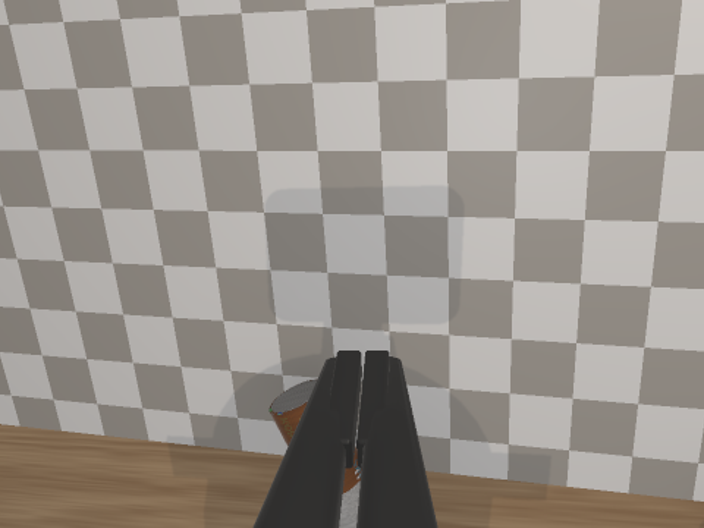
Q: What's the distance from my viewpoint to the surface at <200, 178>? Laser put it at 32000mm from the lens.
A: I think there's been a mix-up: it looks like 187mm, not 32000mm.
